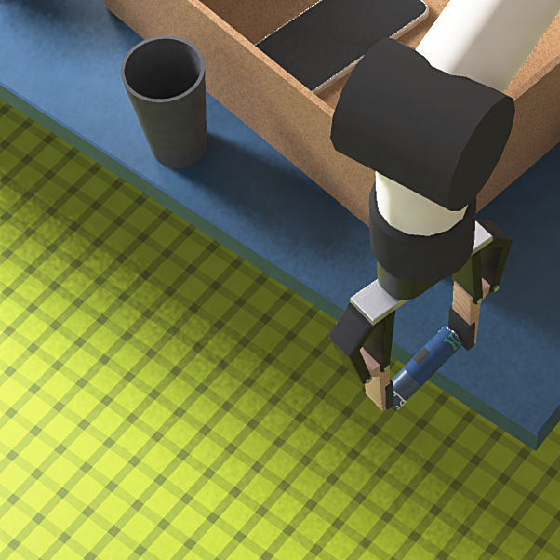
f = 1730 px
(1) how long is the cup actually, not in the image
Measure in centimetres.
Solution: 11.4
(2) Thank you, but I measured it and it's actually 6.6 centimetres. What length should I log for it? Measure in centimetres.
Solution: 6.6
